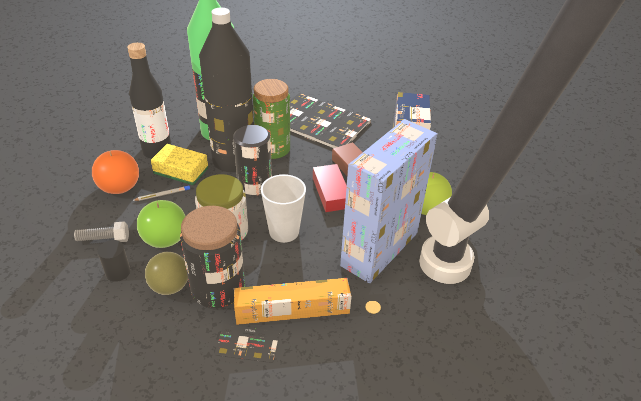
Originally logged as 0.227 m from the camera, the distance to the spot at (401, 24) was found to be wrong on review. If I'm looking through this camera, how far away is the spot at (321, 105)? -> About 1.294 m from the camera.
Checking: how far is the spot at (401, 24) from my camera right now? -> The spot at (401, 24) sits about 1.636 m away.
